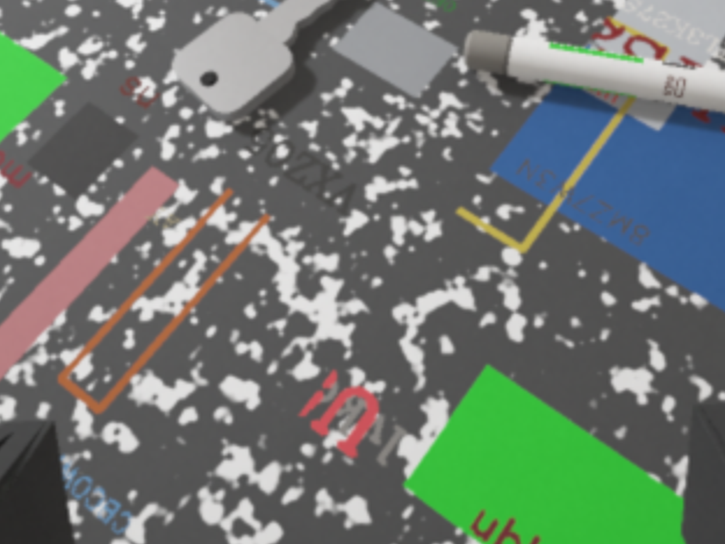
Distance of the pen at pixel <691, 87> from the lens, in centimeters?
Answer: I'd say 16.7 centimetres.
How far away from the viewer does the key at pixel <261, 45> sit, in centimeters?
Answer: 18.7 centimetres, roughly.
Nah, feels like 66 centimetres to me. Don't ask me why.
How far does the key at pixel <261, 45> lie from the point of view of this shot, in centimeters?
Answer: Maybe 18.7 centimetres.
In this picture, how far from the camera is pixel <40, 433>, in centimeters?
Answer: Around 9.2 centimetres.
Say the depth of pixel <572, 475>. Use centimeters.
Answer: Maybe 15.1 centimetres.
